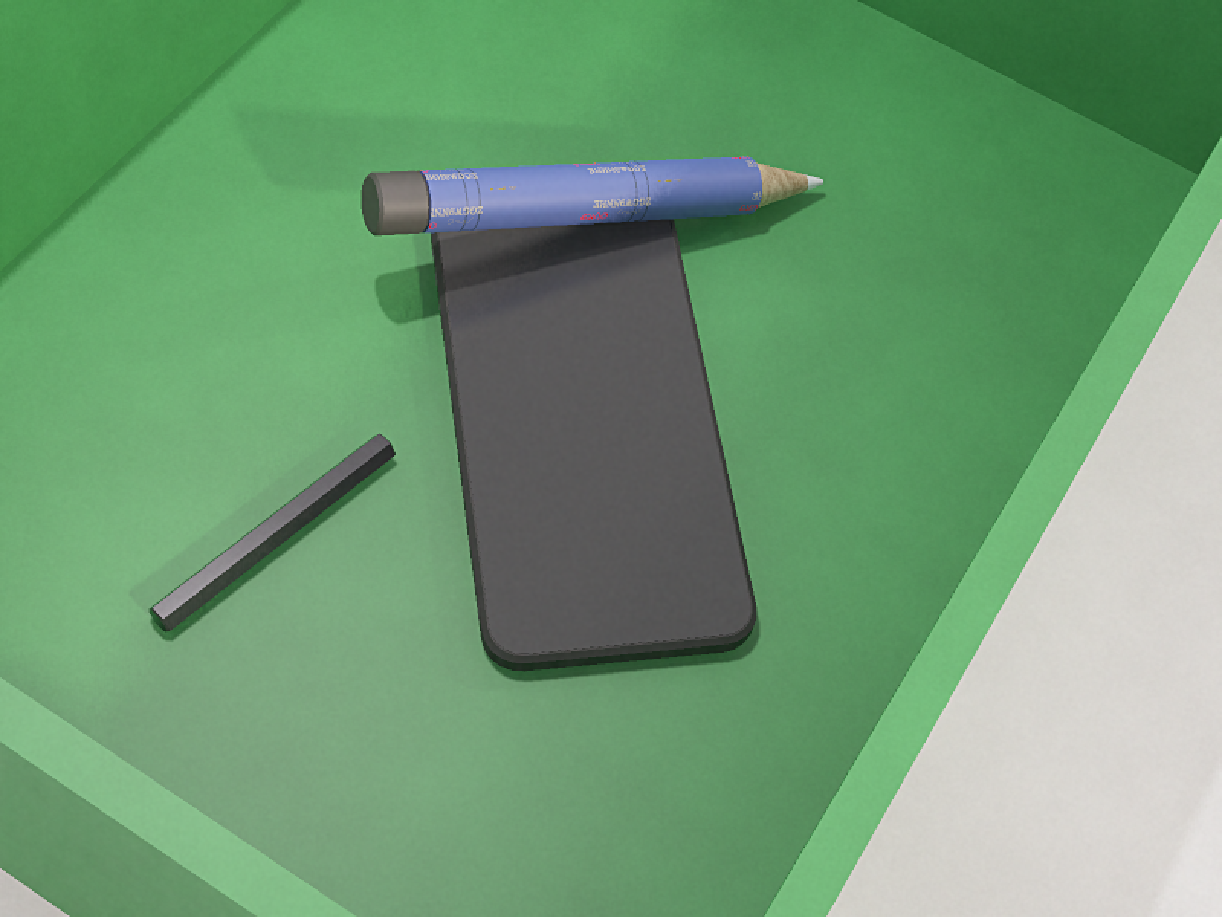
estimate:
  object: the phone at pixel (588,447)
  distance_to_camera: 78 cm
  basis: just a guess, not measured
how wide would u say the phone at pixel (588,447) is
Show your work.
Distance from the camera ≈ 50.0 cm
Endpoints: (459, 457), (717, 424)
Apparent size = √((717 − 459)² + (457 − 424)²) = 260 px
Focal length ≈ 1780 px
Actual size = distance from the camera × apparent size / focal length = 50.0 × 260 / 1780 = 7.3 cm
